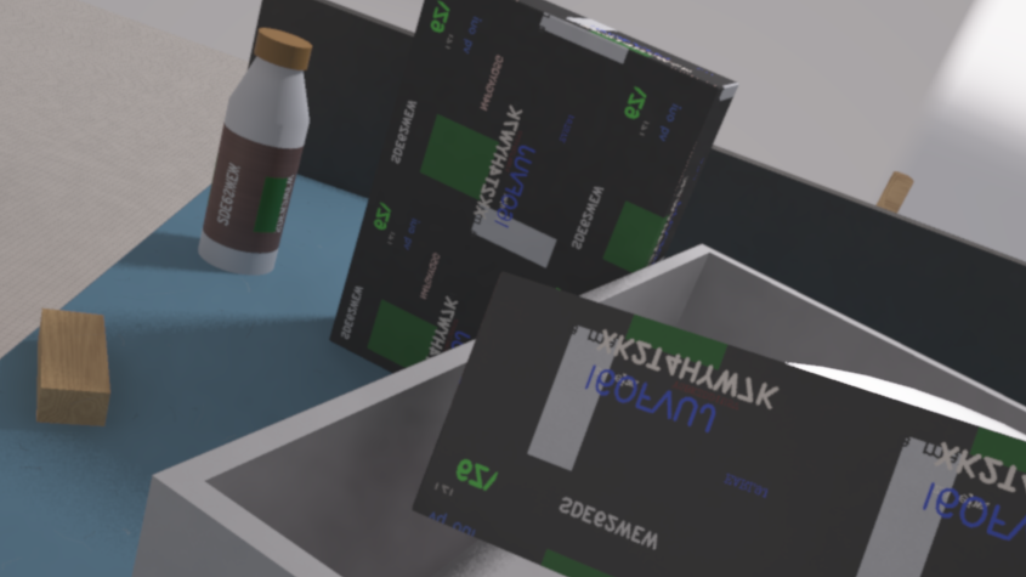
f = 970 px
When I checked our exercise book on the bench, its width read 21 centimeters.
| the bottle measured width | 4.5 centimeters. |
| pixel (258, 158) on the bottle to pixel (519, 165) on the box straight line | 17.2 centimeters. |
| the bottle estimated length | 14.4 centimeters. |
